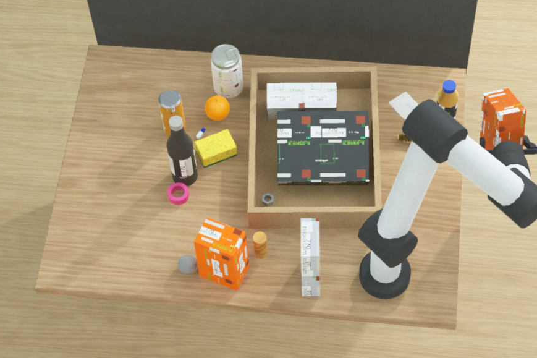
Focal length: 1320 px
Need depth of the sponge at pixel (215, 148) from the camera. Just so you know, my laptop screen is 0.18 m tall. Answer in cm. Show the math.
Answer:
Real span ≈ 9.1 cm
Edges: (198, 155), (233, 141)
Apparent span = √((233 - 198)² + (155 - 141)²) = 38 px
Distance from the camera = focal length · real span / apparent span = 1320 · 9.1 / 38 = 316.1 cm
